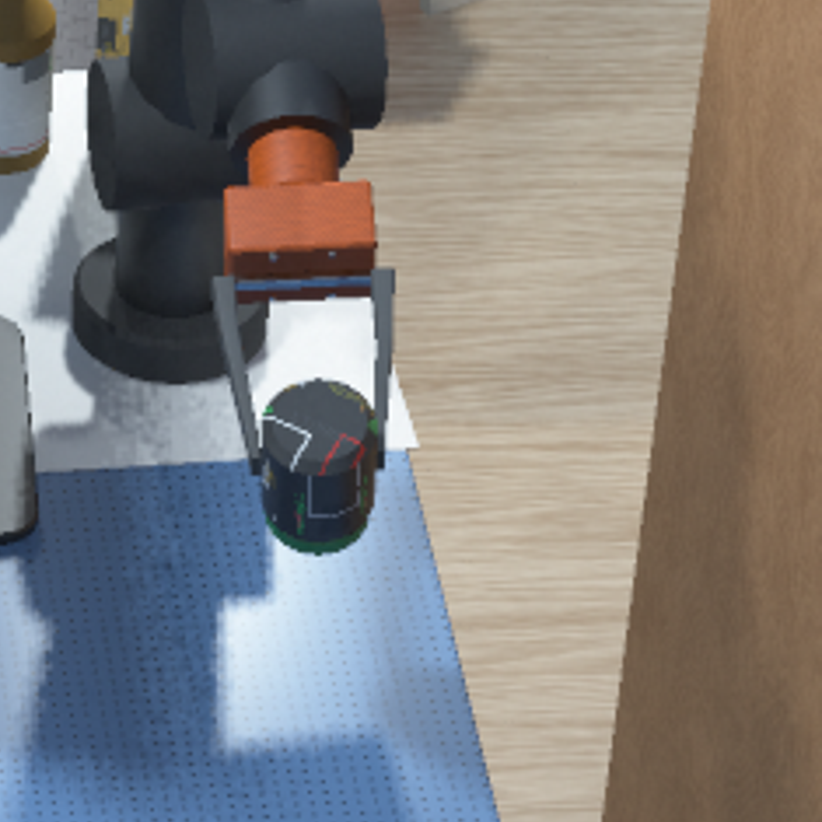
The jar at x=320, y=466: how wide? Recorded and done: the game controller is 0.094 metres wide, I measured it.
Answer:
0.06 metres
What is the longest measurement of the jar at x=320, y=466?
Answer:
0.1 metres
